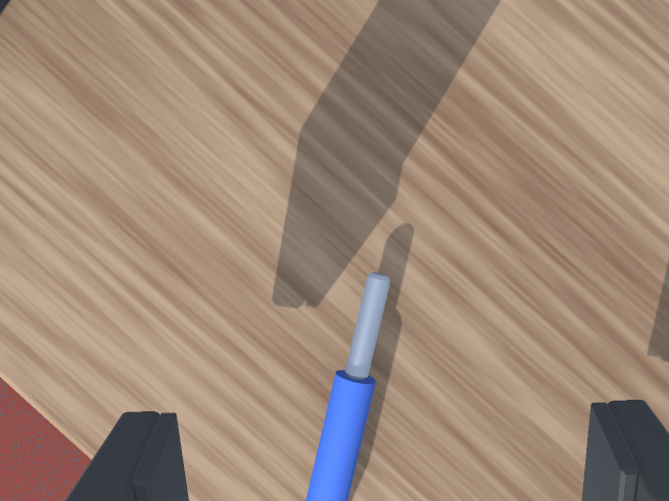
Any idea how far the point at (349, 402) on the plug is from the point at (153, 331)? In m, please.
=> 0.038m or so.
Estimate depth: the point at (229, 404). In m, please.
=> 0.142m from the camera.
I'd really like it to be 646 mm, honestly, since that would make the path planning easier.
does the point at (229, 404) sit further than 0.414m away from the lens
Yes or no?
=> No
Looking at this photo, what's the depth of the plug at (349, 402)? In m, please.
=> Its depth is about 0.131m.
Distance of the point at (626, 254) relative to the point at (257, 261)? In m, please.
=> About 0.062m.
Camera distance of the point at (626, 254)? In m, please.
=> The point at (626, 254) sits about 0.13m away.
